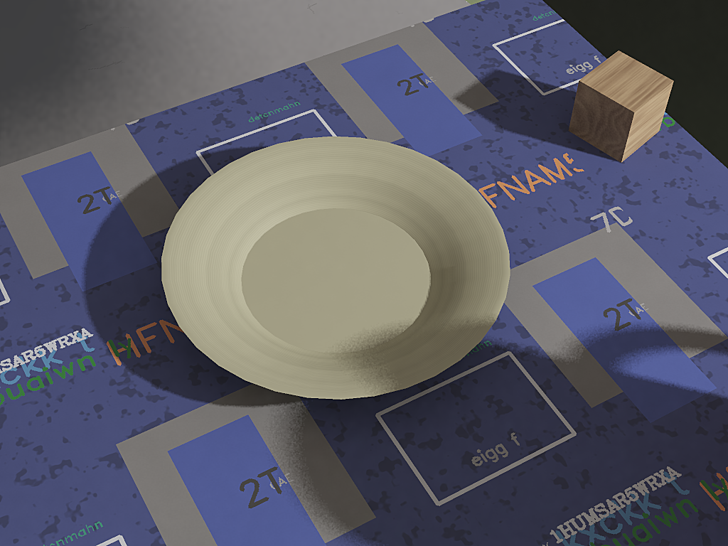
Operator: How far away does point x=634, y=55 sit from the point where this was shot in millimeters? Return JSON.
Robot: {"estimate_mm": 1009}
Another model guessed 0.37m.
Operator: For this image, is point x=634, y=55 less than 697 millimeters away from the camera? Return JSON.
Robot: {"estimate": false}
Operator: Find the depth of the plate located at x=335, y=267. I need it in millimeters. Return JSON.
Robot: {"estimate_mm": 475}
